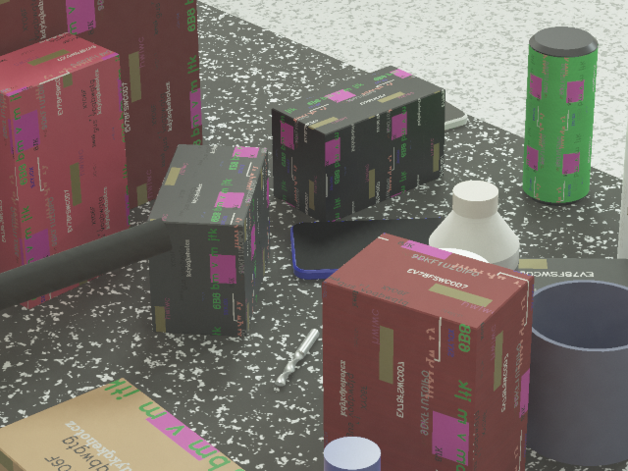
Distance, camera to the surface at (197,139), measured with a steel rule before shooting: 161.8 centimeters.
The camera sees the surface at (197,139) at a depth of 161.8 centimeters.
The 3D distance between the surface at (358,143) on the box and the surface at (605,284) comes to 31.6 centimeters.
